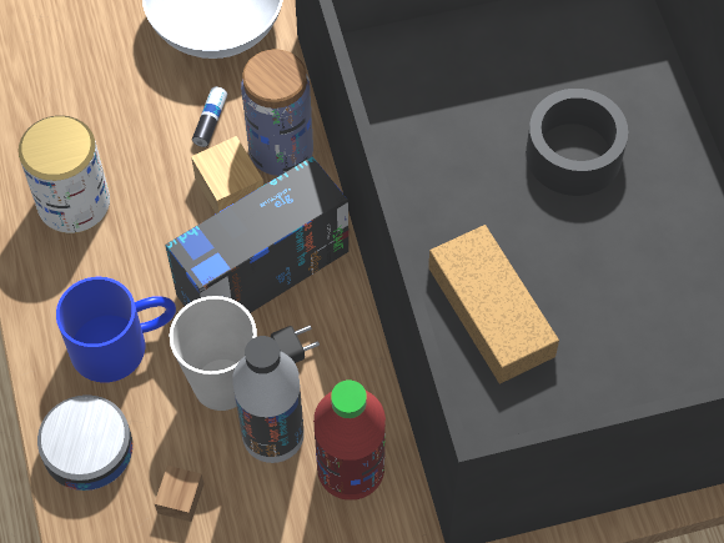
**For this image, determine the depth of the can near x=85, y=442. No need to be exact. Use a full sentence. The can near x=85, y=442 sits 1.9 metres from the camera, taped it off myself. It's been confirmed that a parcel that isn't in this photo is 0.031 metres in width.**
In camera coordinates, the can near x=85, y=442 has a depth of 1.9 metres.

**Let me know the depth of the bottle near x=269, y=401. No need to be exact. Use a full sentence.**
Relative to the camera, the bottle near x=269, y=401 sits at a depth of 1.8 metres.

